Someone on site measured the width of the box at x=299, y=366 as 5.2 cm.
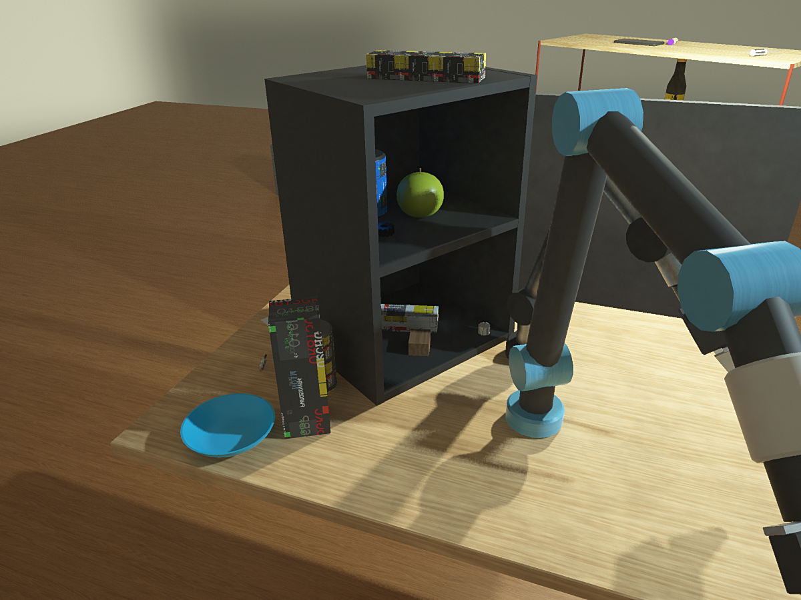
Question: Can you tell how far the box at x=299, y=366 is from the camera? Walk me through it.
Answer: Real size ≈ 5.2 cm (your figure)
Edge pixels: (275, 370), (324, 365)
Size in pixels = √((324 − 275)² + (370 − 365)²) = 49 px
Focal length ≈ 600 px
Distance = focal length × real size / size in pixels = 600 × 5.2 / 49 = 63.7 cm
